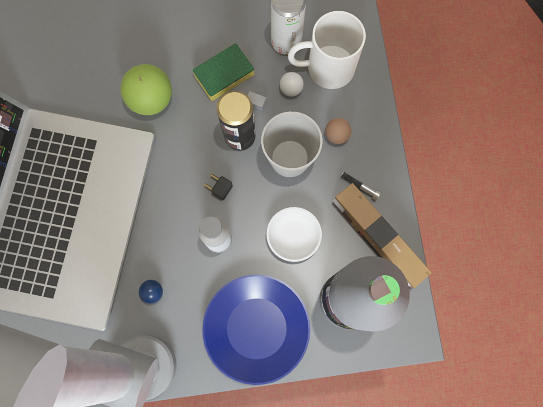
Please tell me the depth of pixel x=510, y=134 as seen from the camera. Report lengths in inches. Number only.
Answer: 65.7
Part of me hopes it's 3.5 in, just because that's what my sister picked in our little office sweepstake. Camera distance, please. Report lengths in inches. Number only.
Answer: 65.7
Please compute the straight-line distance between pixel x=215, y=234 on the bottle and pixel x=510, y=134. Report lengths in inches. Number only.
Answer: 46.9
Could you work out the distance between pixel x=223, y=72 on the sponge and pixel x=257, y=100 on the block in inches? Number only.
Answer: 2.9
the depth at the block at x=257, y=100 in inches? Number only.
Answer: 37.4
